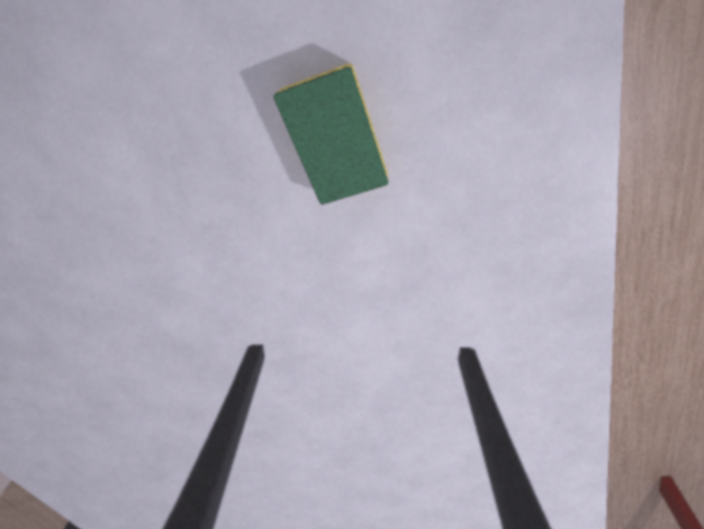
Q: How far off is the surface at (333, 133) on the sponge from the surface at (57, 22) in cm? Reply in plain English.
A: Straight-line distance, the surface at (333, 133) on the sponge to the surface at (57, 22): 24 cm.
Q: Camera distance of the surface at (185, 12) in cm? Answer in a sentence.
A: Seen from the camera, the surface at (185, 12) lies at a depth of 32 cm.
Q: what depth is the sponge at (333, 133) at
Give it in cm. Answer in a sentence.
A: The camera sees the sponge at (333, 133) at a depth of 34 cm.
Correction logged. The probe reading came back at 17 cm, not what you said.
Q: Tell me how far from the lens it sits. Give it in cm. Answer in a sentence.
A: The camera sees the sponge at (333, 133) at a depth of 17 cm.
